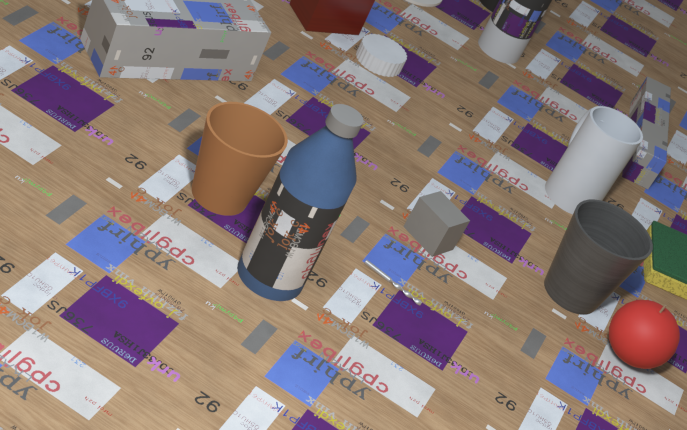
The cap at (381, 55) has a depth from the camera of 158 cm.
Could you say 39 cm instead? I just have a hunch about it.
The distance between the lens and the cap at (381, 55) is 158 cm.
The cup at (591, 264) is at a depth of 132 cm.
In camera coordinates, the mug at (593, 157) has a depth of 147 cm.
